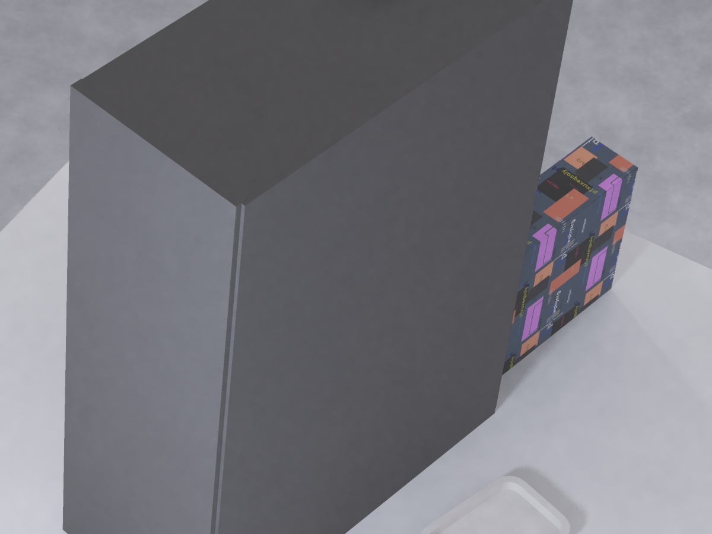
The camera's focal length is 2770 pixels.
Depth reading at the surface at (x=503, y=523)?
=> approx. 2.61 m
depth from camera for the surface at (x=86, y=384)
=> approx. 2.39 m
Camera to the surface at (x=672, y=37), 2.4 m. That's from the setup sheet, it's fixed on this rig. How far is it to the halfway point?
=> 1.2 m
